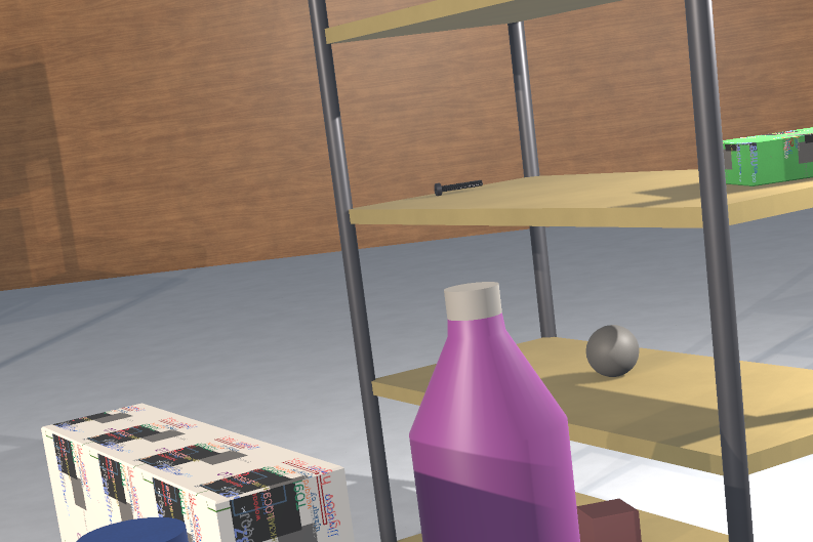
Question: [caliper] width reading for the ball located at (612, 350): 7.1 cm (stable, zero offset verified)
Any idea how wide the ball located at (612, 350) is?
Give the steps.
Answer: Physical span ≈ 7.1 cm, as given
Answer: 7.1 cm
